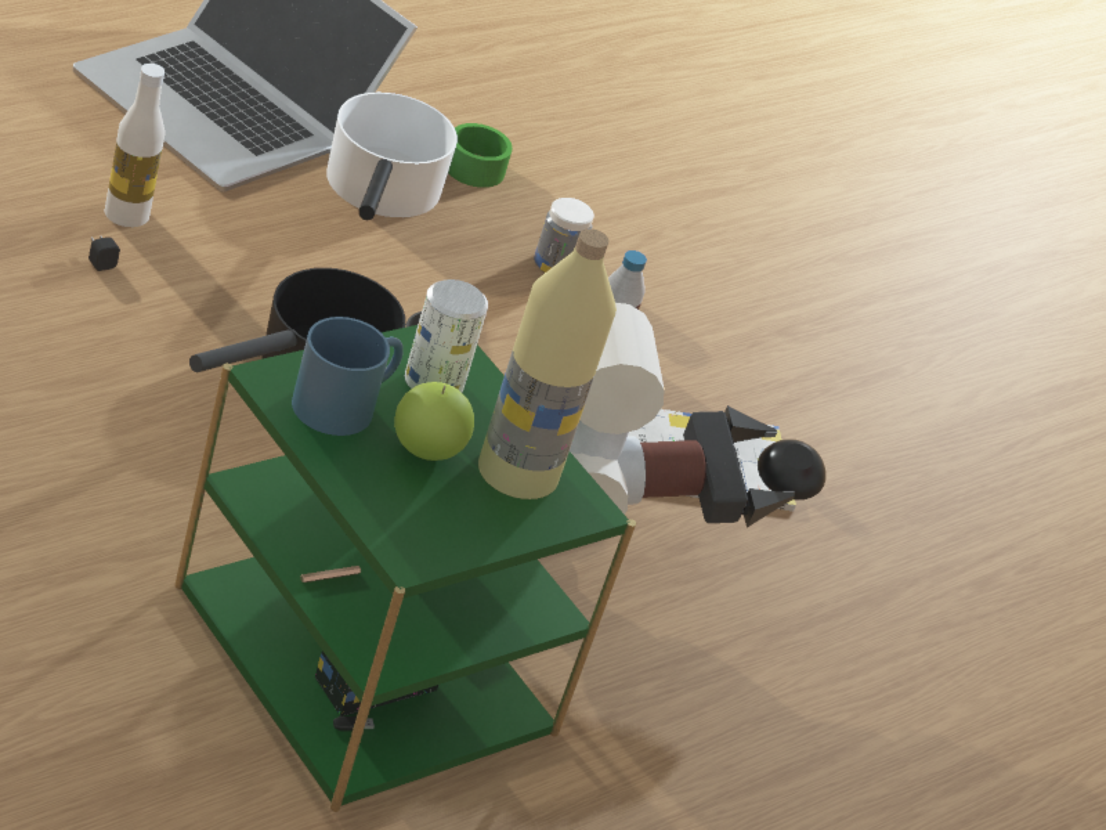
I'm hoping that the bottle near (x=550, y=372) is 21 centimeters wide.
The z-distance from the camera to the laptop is 372 centimeters.
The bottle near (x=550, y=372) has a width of 9 centimeters.
